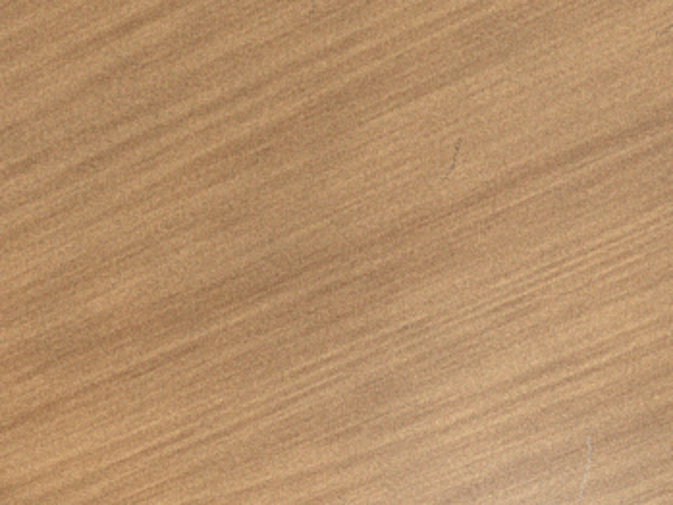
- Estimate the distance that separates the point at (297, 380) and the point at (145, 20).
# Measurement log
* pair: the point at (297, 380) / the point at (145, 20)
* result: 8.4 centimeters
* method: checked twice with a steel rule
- Using the given value, 8.4 centimeters.
